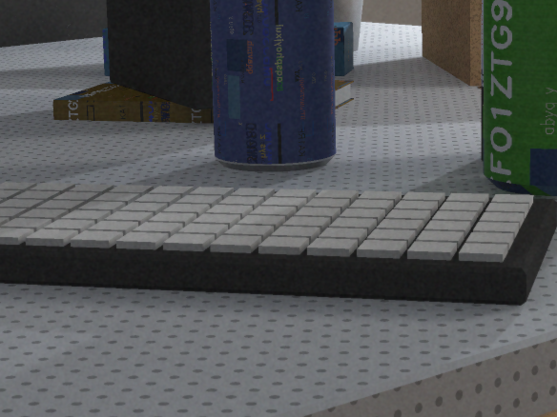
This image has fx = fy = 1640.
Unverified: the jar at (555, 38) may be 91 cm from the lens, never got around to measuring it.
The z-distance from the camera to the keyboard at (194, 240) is 63 cm.
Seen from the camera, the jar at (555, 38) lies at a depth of 76 cm.
